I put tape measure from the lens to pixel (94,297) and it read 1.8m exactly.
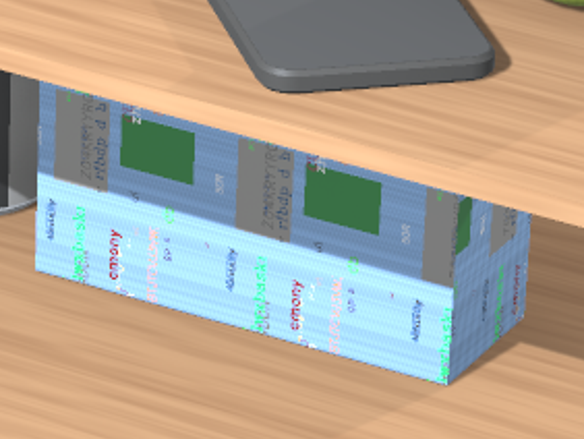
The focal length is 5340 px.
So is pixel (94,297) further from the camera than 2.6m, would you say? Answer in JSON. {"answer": false}
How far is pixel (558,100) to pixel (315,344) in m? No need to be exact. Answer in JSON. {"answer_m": 0.2}
